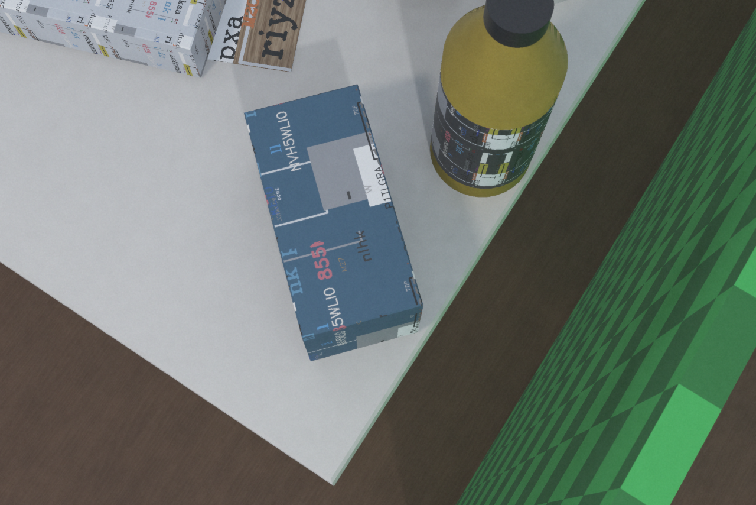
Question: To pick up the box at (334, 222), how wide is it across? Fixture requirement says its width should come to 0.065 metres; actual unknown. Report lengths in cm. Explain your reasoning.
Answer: Distance ≈ 50.4 cm
Edge pixels: (276, 237), (393, 206)
Apparent size = √((393 - 276)² + (237 - 206)²) = 121 px
Focal length ≈ 970 px
Actual size = distance × apparent size / focal length = 50.4 × 121 / 970 = 6.3 cm
